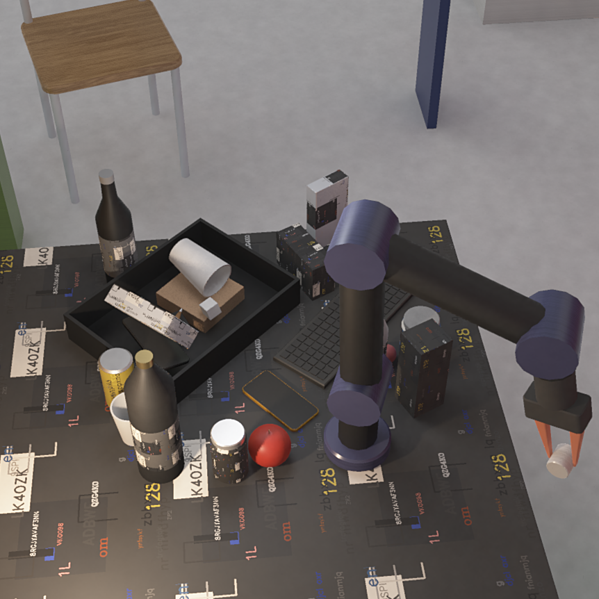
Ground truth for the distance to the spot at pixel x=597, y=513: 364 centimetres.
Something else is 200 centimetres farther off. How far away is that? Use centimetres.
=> 564 centimetres
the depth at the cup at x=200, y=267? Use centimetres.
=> 302 centimetres
